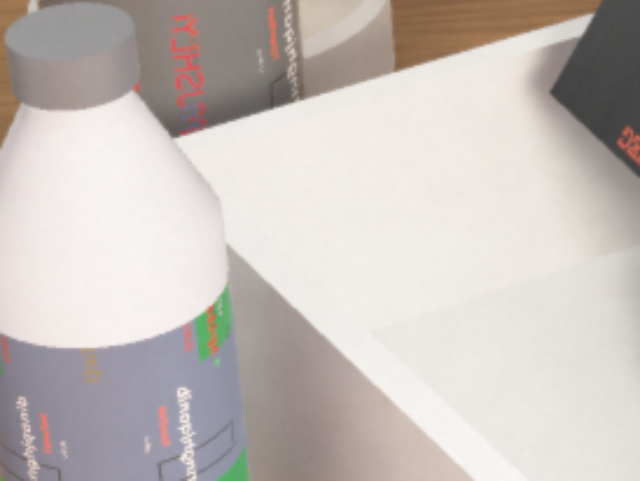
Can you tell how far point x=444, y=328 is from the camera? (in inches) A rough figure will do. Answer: 42 inches.
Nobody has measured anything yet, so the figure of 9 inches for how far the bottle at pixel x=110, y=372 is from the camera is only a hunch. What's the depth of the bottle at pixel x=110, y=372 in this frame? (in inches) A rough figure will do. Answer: 35 inches.
